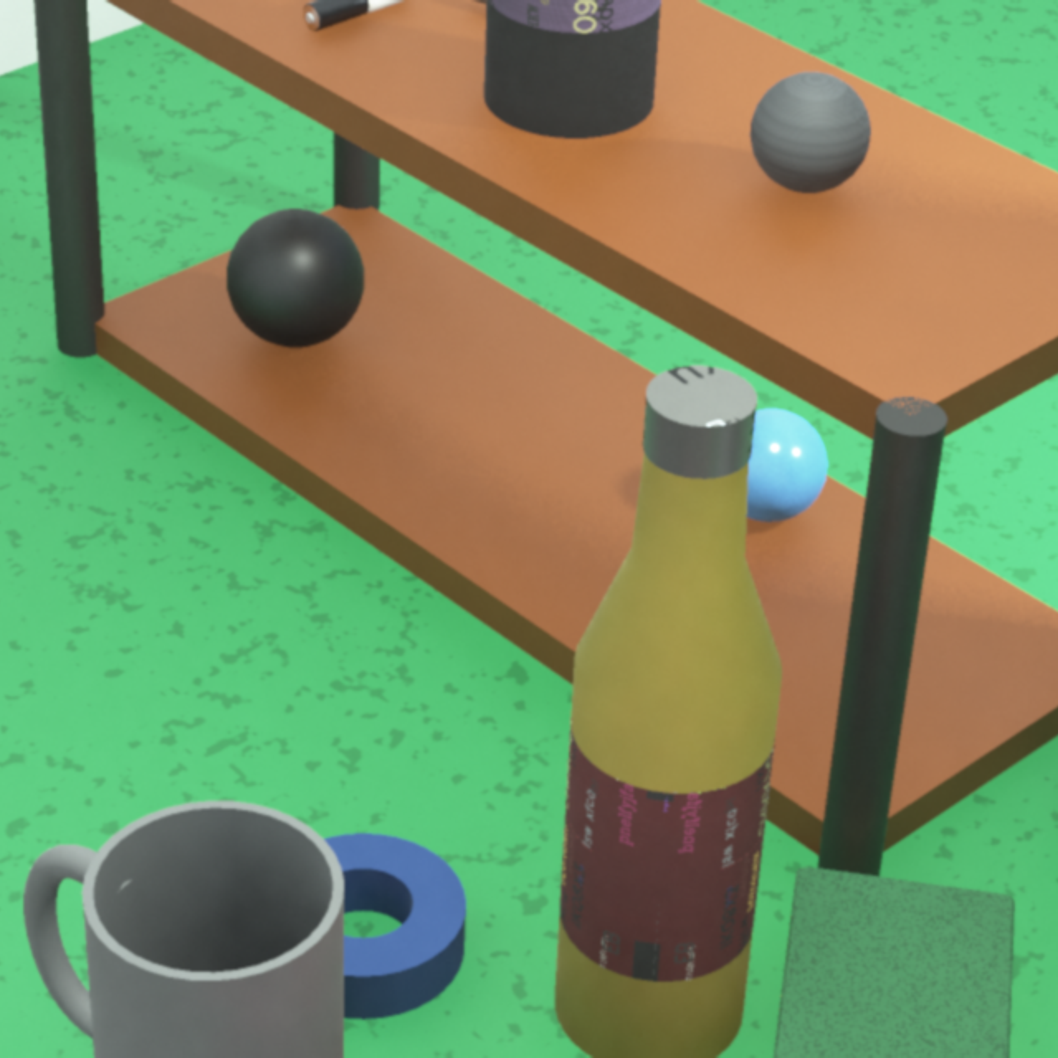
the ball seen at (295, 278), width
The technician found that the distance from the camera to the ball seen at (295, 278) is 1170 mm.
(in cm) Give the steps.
Depth = 117.0 cm (from the question)
Endpoints: (227, 277), (362, 277)
Apparent span = 362 - 227 = 135 px
Focal length ≈ 2900 px
Physical span = depth × apparent span / focal length = 117.0 × 135 / 2900 = 5.4 cm
